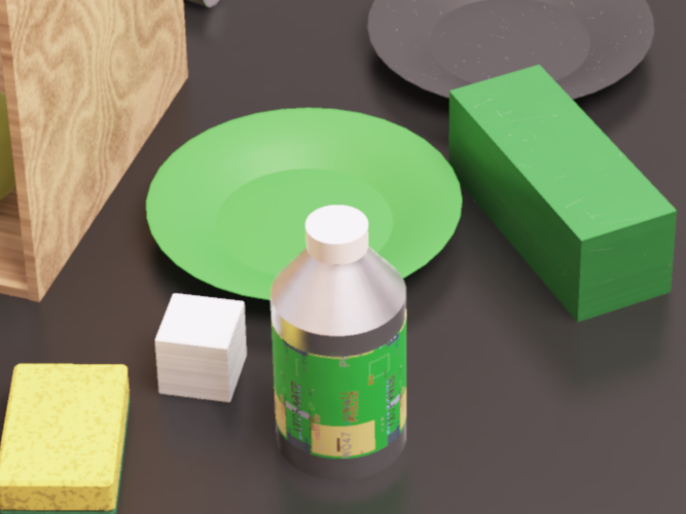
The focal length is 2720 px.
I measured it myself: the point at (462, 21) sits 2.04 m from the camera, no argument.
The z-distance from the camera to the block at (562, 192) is 1.77 m.
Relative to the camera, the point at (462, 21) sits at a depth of 2.04 m.
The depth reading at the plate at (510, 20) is 2.04 m.
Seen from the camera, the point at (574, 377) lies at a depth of 1.73 m.
